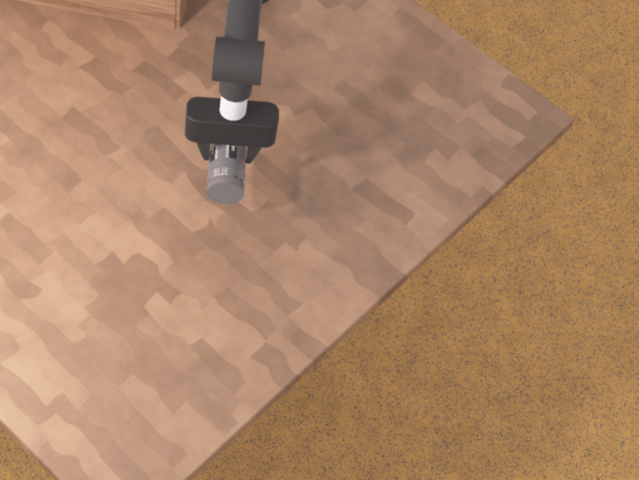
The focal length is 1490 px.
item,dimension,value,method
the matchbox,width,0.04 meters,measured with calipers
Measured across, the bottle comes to 0.06 meters.
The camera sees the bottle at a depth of 2.49 meters.
